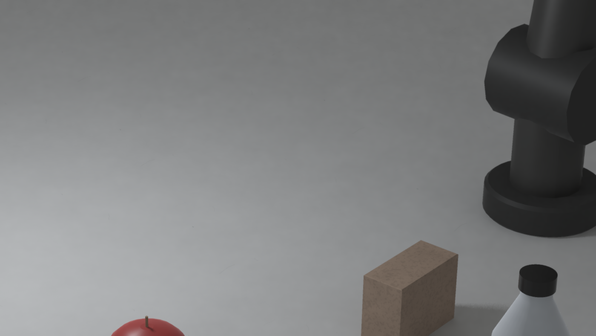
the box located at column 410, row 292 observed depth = 1.54 m
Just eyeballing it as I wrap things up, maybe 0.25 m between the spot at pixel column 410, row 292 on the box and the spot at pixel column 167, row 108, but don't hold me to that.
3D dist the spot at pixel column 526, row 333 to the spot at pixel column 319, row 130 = 0.75 m
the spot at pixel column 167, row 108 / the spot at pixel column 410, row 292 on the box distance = 0.62 m
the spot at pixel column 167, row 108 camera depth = 2.07 m
